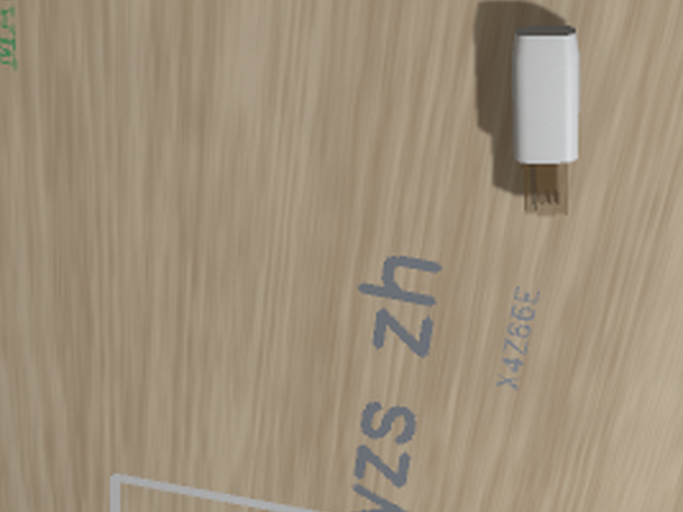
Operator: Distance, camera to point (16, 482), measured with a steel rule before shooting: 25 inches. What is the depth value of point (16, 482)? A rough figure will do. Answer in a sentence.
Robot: The answer is 25 inches.
